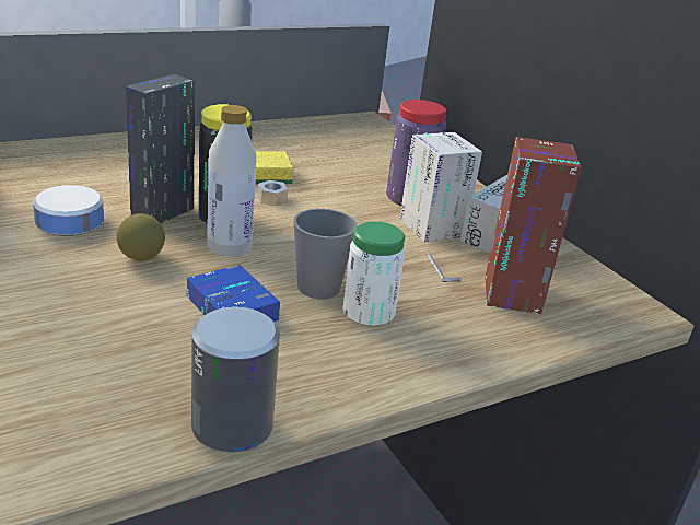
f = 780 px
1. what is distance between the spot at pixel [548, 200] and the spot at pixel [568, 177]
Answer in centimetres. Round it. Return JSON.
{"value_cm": 3}
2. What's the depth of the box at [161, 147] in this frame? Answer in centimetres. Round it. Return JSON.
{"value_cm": 99}
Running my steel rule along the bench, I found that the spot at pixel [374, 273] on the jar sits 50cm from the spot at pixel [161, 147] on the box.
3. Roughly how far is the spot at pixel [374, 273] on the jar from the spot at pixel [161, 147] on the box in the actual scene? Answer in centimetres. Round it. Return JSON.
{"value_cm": 50}
